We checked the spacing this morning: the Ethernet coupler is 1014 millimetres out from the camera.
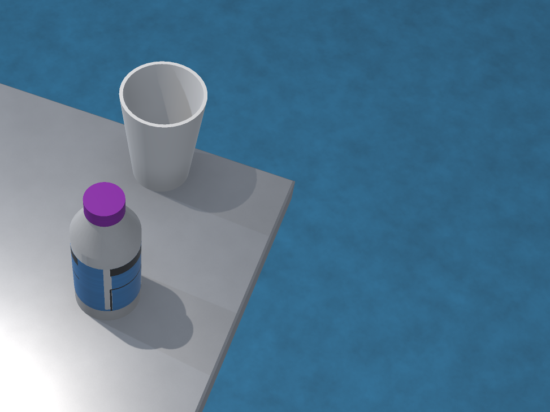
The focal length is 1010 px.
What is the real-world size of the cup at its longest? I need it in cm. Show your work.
Distance ≈ 84.9 cm
Opposite edges: (157, 61), (179, 185)
Apparent size = sqrt((179 - 157)^2 + (185 - 61)^2) = 126 px
Actual size = distance * apparent size / focal length = 84.9 * 126 / 1010 = 10.6 cm
